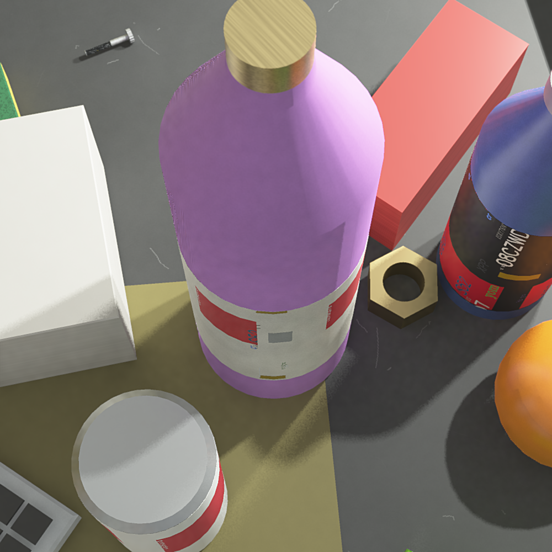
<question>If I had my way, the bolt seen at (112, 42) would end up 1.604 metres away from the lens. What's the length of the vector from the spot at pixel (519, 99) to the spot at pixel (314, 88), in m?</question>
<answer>0.165 metres</answer>
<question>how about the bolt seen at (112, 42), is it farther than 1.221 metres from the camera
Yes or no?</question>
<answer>no</answer>
